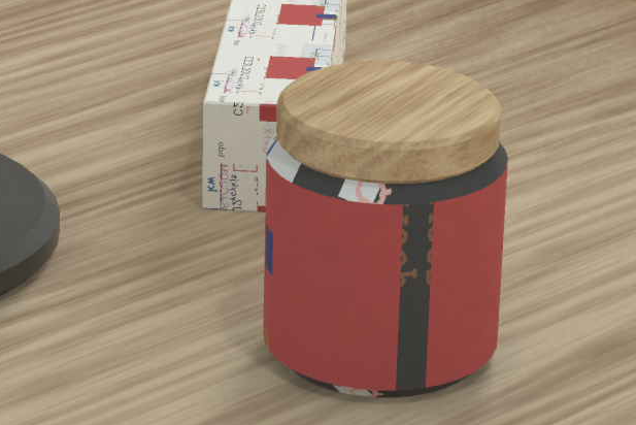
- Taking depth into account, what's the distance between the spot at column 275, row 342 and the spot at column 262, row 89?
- 0.151 m
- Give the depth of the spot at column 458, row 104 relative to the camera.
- 0.95 m
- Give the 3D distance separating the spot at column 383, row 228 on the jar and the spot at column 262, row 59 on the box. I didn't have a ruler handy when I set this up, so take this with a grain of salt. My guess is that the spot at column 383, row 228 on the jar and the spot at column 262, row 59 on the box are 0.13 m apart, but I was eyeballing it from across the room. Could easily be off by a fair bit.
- 0.206 m
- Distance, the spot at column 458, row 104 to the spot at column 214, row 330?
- 0.126 m
